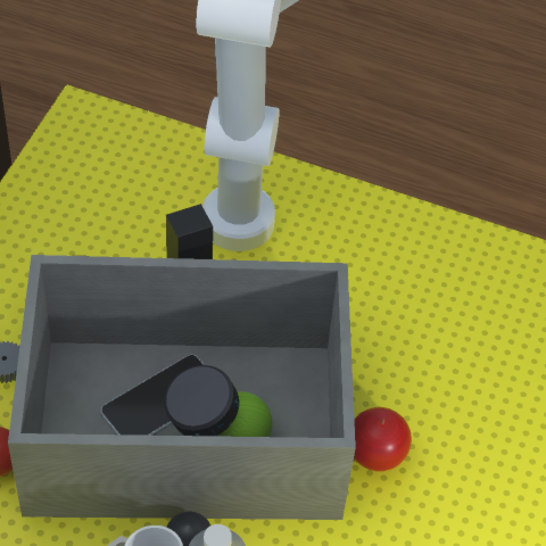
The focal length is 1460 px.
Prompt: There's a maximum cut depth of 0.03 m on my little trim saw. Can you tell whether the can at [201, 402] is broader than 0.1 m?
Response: No.

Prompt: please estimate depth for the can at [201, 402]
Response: 1.72 m.

